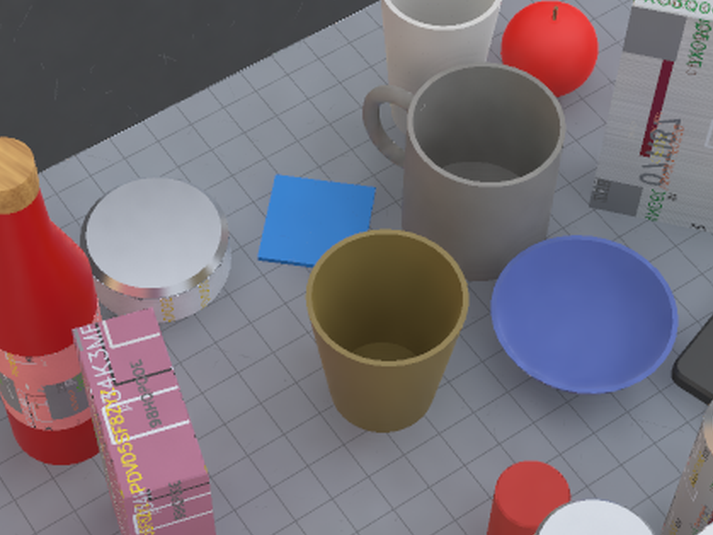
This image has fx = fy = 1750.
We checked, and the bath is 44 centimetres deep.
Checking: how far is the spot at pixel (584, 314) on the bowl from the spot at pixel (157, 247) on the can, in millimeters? The vector from the spot at pixel (584, 314) on the bowl to the spot at pixel (157, 247) on the can has a length of 247 millimeters.
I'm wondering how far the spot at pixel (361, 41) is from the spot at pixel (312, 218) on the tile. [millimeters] The direct distance between the spot at pixel (312, 218) on the tile and the spot at pixel (361, 41) works out to 145 millimeters.
